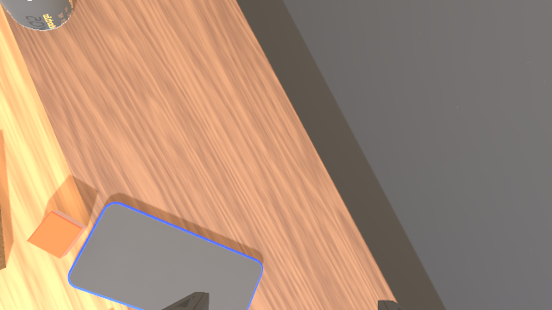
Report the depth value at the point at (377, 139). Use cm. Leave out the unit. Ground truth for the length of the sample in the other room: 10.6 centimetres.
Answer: 57.8
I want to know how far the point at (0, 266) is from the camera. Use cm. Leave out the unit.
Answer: 27.2
